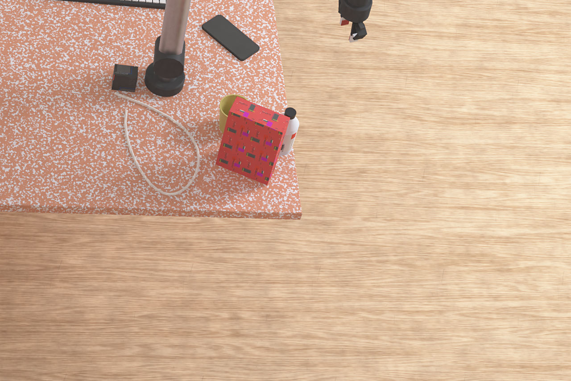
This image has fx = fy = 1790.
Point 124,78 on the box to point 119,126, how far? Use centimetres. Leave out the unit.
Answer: 13
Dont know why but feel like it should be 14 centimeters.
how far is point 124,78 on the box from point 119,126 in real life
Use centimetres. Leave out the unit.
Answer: 13
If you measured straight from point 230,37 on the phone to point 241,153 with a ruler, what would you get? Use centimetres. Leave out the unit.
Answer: 47
